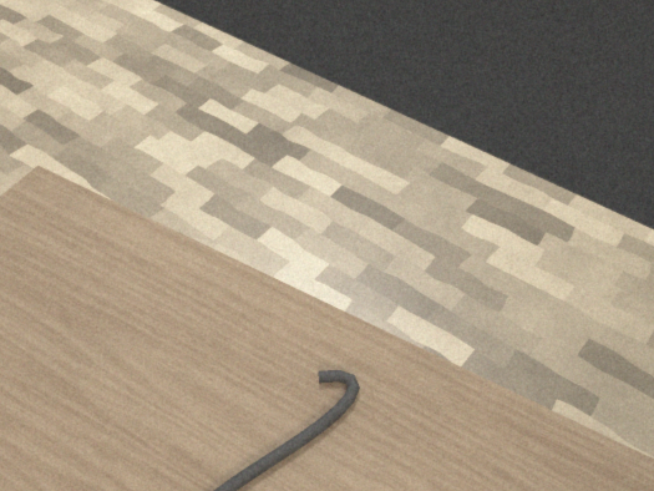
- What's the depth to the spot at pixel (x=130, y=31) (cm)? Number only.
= 61.5
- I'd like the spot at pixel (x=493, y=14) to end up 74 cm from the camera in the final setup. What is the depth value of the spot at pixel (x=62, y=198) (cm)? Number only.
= 48.1
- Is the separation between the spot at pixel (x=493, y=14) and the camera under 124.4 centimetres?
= no
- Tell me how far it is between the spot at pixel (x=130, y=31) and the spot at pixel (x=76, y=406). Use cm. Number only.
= 36.5
